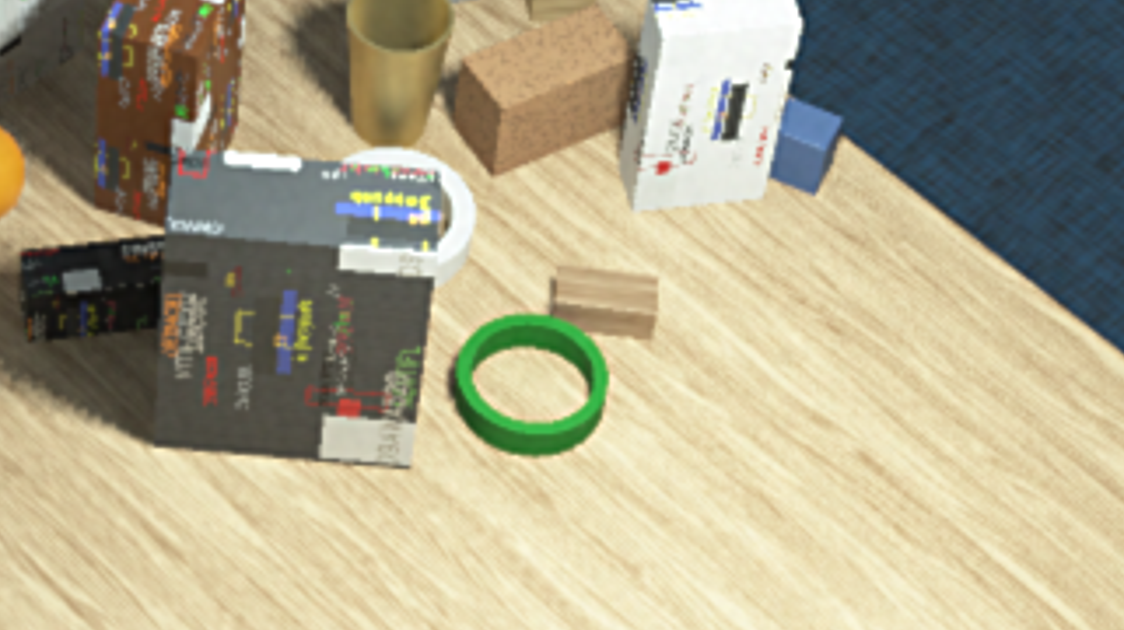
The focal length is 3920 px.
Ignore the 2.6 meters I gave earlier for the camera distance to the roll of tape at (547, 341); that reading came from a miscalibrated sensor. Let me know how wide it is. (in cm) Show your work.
Distance from the camera ~ 241.6 cm
Opposite edges: (456, 385), (607, 385)
Apparent size = 607 - 456 = 151 px
Physical size = distance from the camera * apparent size / focal length = 241.6 * 151 / 3920 = 9.3 cm
